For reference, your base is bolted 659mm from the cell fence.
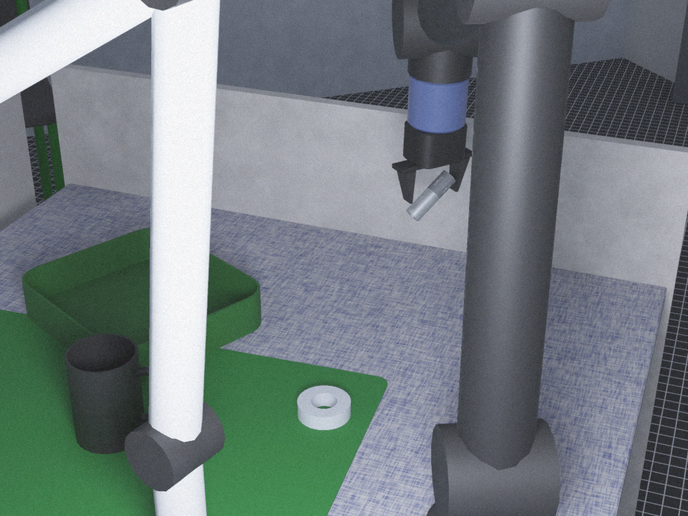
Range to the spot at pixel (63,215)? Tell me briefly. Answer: 1797mm or so.
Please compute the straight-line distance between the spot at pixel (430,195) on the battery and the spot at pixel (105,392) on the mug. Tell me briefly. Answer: It's about 462mm.
